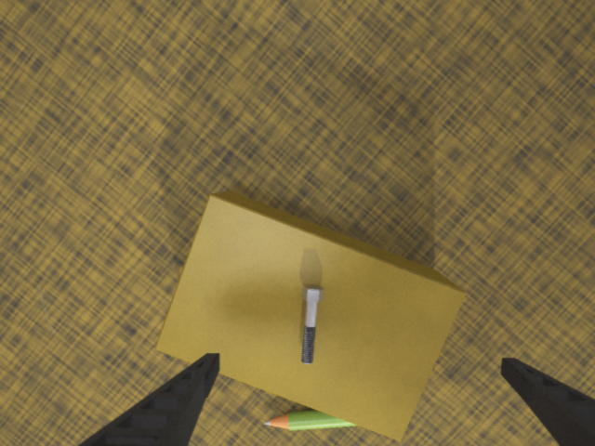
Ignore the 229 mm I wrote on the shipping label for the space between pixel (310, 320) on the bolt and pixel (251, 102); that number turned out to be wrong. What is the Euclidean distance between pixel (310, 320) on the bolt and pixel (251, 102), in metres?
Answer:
0.131 metres
